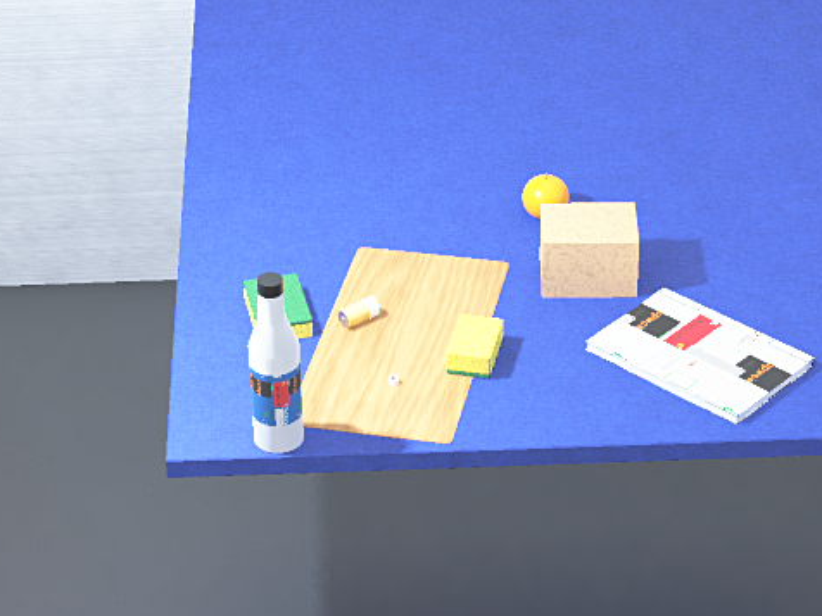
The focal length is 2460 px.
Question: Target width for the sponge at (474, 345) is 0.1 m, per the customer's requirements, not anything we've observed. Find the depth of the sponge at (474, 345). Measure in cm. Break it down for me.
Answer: Real span ≈ 6.2 cm
Endpoints: (451, 343), (500, 349)
Span in the image = √((500 − 451)² + (349 − 343)²) = 49 px
Depth = focal length × real span / span in the image = 2460 × 6.2 / 49 = 311.3 cm
